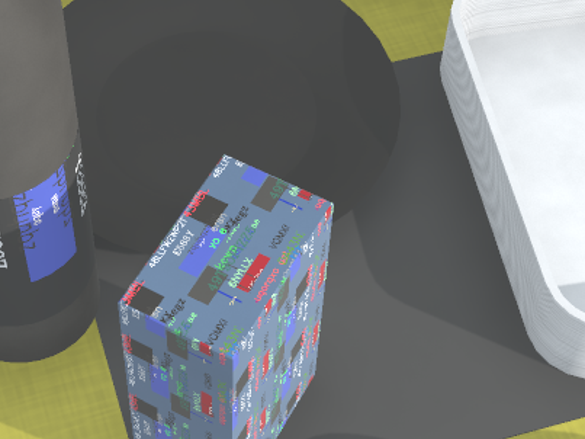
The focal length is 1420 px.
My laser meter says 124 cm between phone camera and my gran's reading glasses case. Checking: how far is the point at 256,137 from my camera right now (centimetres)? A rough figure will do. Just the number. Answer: 88
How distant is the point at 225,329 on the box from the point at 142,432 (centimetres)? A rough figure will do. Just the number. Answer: 13
